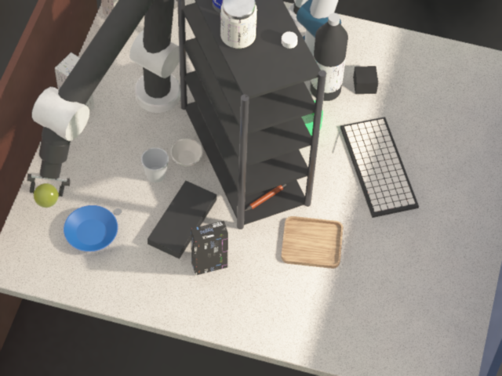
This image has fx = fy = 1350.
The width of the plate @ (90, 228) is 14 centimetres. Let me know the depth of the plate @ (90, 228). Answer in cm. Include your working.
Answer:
True span = 14.0 cm (from the question)
Endpoints: (63, 228), (118, 228)
Apparent span = 118 − 63 = 55 px
Distance from the camera = focal length × true span ÷ apparent span = 1350 × 14.0 ÷ 55 = 343.6 cm
